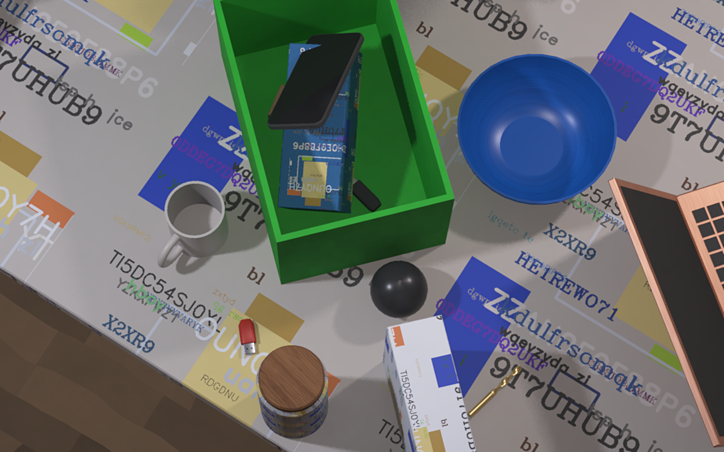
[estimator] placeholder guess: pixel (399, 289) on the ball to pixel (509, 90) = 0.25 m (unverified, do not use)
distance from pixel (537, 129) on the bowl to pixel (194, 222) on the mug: 0.43 m
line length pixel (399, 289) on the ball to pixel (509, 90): 0.3 m
